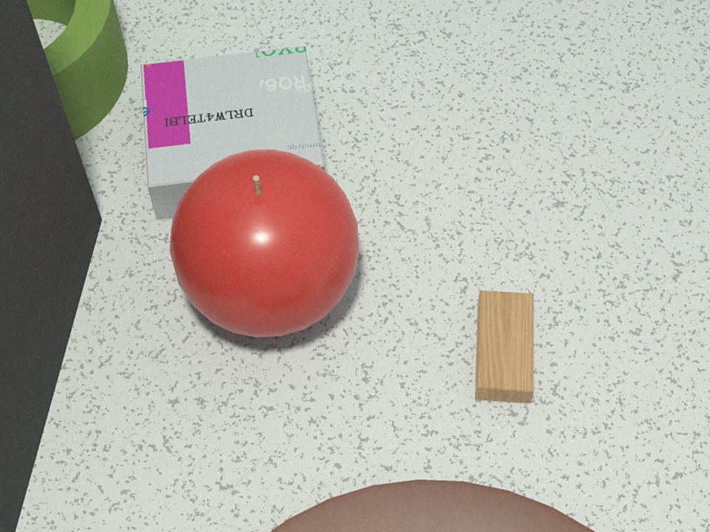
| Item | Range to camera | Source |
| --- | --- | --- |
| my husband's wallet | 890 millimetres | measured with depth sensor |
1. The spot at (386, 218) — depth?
553 millimetres
